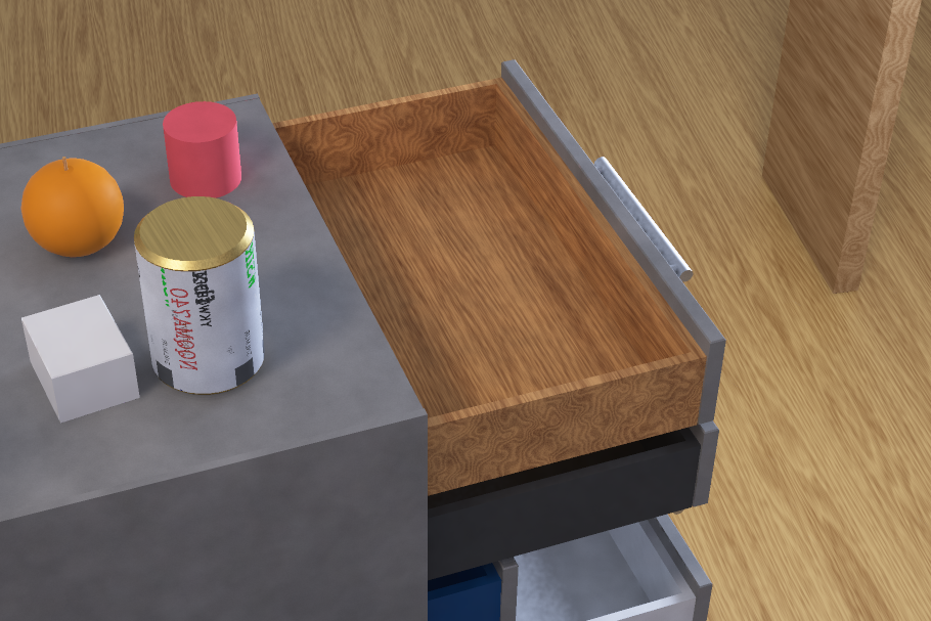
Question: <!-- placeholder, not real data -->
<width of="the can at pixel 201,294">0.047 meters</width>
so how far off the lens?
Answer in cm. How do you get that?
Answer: Physical span ≈ 7.2 cm
Endpoints: (144, 303), (258, 287)
Span in pixels = √((258 - 144)² + (303 - 287)²) = 115 px
Focal length ≈ 1700 px
Distance = focal length × physical span / span in pixels = 1700 × 7.2 / 115 = 106.4 cm
